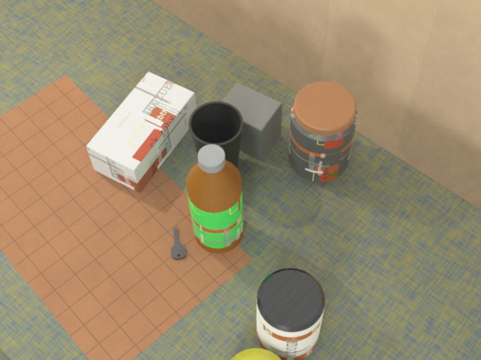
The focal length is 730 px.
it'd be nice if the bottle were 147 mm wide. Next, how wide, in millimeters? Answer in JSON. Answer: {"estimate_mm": 62}
